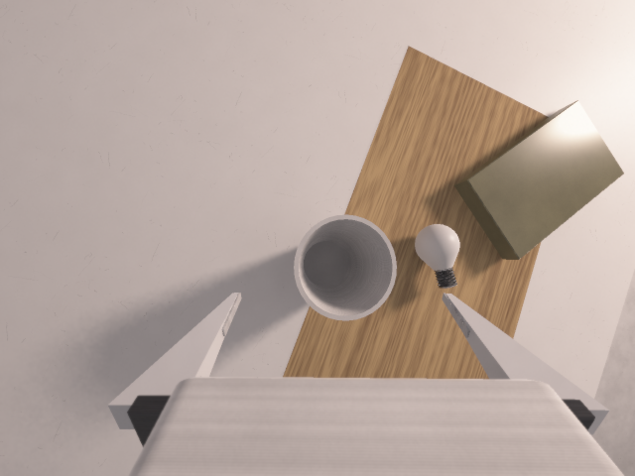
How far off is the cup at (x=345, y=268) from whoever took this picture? 25.5 cm.
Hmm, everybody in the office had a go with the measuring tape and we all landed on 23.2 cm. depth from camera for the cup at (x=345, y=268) 23.2 cm.
